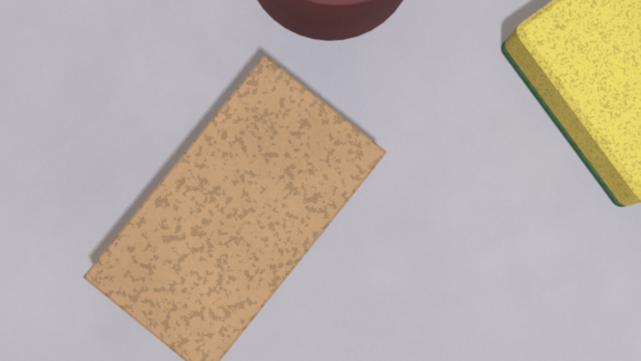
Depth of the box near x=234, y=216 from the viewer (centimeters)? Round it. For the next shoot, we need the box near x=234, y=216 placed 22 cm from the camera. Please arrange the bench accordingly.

38 cm

